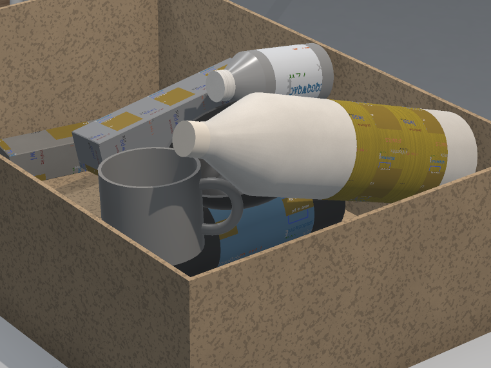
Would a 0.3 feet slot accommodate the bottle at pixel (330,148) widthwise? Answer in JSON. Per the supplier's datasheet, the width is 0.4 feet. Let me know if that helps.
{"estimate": false}
